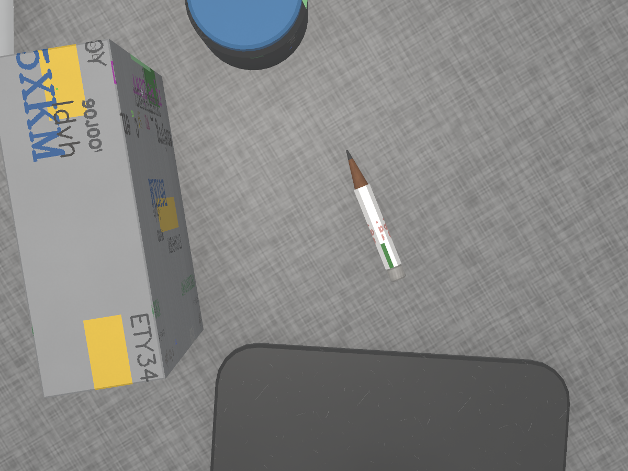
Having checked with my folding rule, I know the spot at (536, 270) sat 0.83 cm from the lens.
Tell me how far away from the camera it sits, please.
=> I think there's been a mix-up: it looks like 0.83m, not 0.83 cm.
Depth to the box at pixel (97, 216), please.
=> 0.61m.
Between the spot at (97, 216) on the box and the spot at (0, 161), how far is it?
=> 0.23m.
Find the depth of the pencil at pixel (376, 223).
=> 0.82m.
